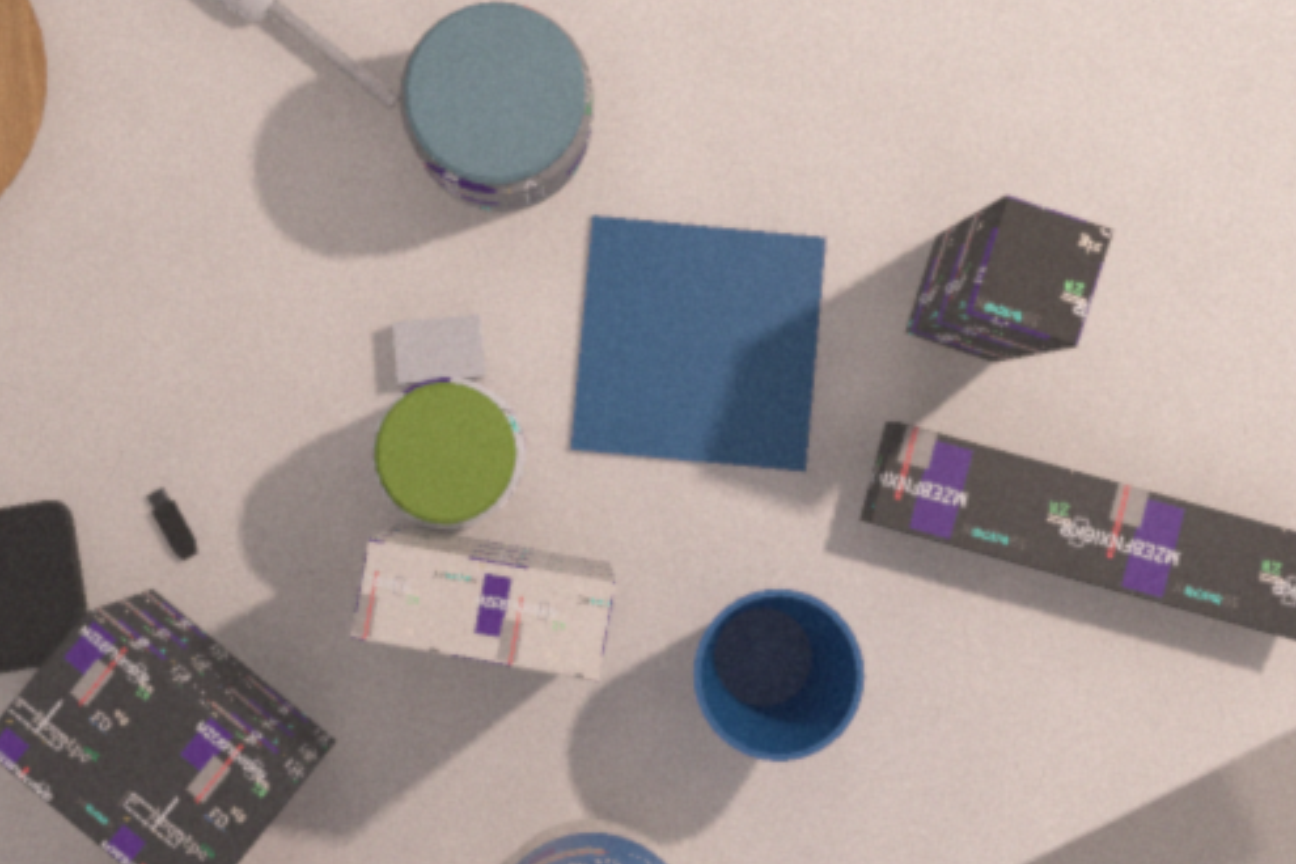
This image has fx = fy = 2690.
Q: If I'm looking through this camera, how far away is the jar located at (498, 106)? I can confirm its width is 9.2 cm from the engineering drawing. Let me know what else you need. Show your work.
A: Real size ≈ 9.2 cm, as given
Edges: (401, 107), (590, 107)
Size in pixels = 590 - 401 = 189 px
Distance from the camera = focal length · real size / size in pixels = 2690 · 9.2 / 189 = 130.9 cm
